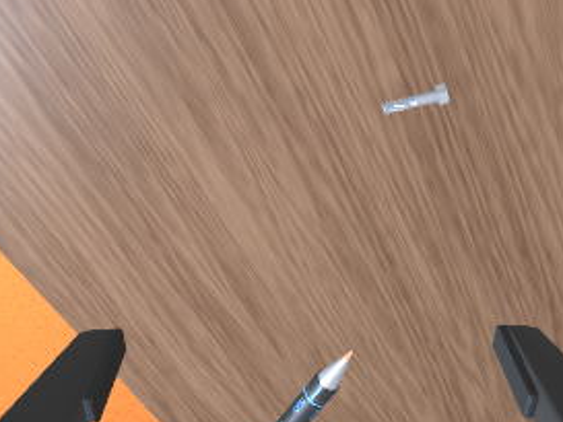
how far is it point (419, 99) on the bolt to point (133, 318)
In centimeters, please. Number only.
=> 14.4
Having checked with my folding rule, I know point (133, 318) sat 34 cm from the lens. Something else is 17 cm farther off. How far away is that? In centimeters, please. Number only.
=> 51
